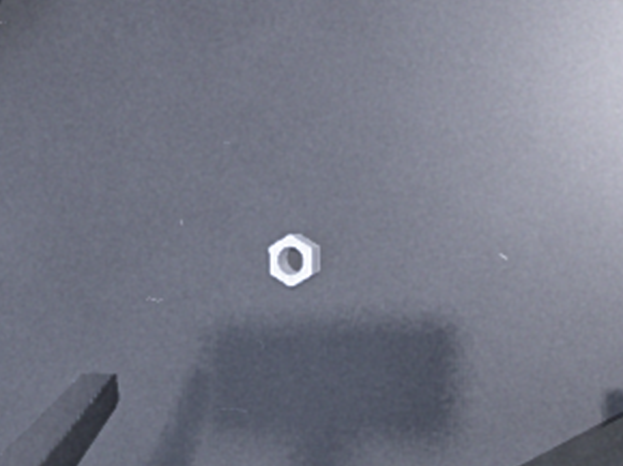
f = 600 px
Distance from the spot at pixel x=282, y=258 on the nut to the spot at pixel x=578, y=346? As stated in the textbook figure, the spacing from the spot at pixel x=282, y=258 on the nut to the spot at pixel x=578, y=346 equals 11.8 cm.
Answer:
11.8 cm
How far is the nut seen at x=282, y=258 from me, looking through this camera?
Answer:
24.5 cm
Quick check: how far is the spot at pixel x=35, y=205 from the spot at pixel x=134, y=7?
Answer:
10.6 cm
